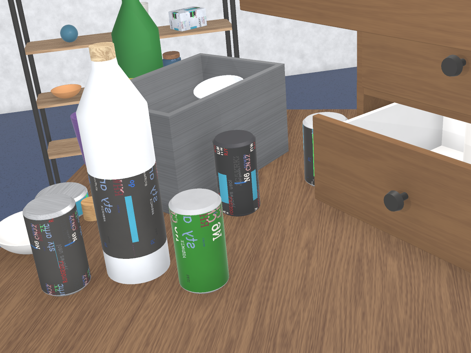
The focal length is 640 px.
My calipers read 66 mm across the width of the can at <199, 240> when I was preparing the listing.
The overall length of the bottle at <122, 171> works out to 325 mm.
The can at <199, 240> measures 66 mm across.
